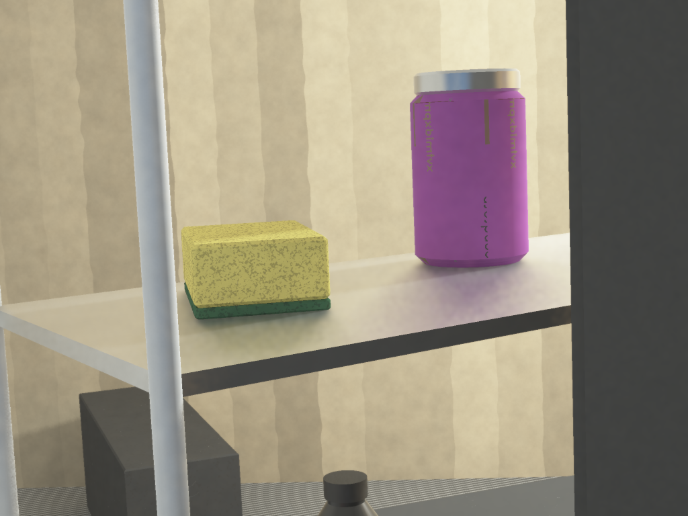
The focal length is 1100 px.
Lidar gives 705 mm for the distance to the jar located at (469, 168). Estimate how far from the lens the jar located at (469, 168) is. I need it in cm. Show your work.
Depth ≈ 70.5 cm (as stated)
There's nothing to calculate: the depth is 70.5 cm.
